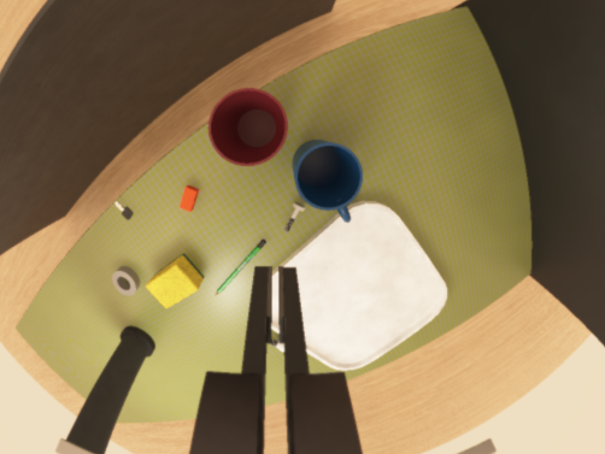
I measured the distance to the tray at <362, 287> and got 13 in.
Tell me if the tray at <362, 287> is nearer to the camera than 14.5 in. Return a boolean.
True
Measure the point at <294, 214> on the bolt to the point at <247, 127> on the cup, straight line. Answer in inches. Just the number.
4.2
